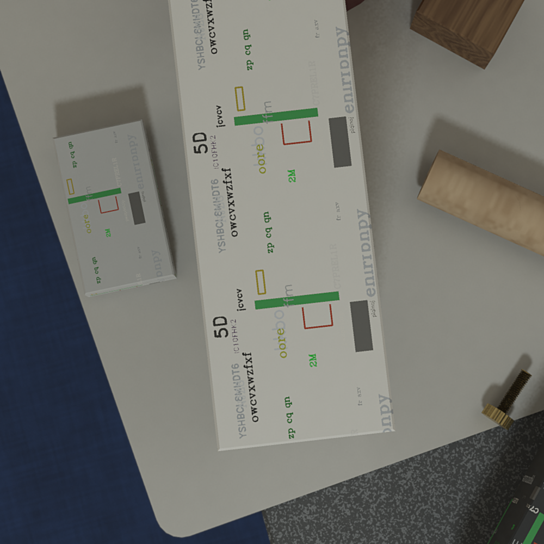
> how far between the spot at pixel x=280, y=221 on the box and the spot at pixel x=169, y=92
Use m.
Approx. 0.24 metres
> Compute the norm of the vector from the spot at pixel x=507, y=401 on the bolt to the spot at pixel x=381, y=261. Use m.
Approx. 0.086 metres
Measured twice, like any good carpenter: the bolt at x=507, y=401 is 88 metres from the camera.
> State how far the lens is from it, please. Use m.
Roughly 0.814 metres. The 88 metres figure must have the wrong number or unit.
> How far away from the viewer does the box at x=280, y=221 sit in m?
Approx. 0.608 metres
